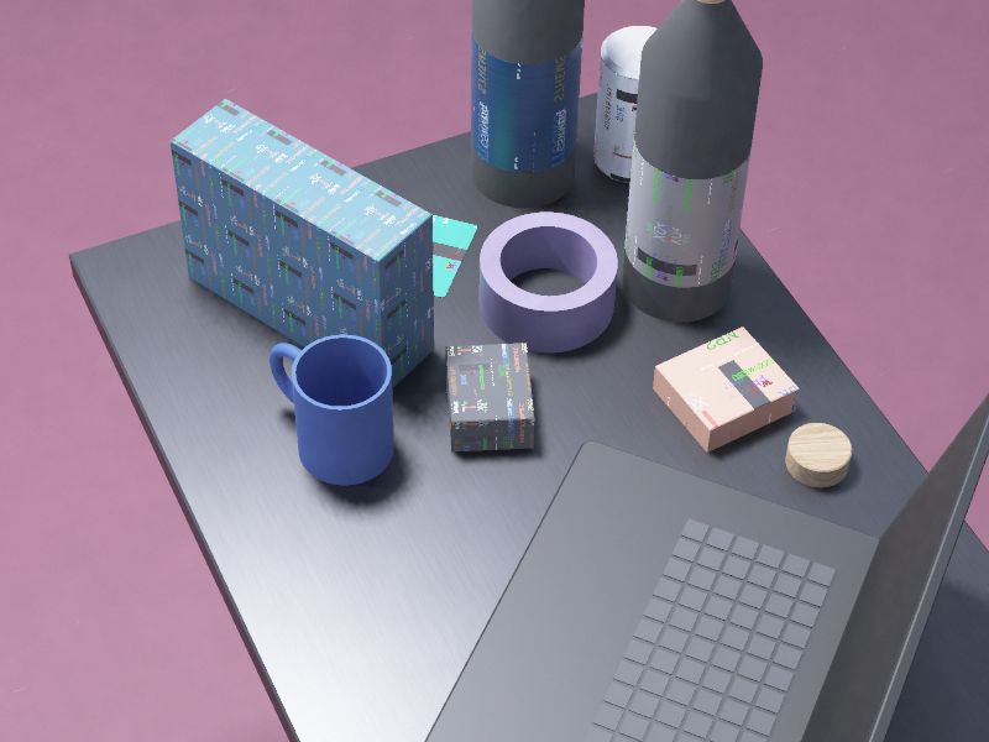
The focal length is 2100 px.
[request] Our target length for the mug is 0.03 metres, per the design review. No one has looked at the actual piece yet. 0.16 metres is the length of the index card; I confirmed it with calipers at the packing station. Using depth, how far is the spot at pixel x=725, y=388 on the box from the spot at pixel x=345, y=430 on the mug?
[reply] 0.29 metres
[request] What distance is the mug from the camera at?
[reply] 1.5 metres
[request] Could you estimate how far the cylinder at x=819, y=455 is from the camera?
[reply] 1.55 metres
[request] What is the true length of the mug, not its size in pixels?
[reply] 0.11 metres
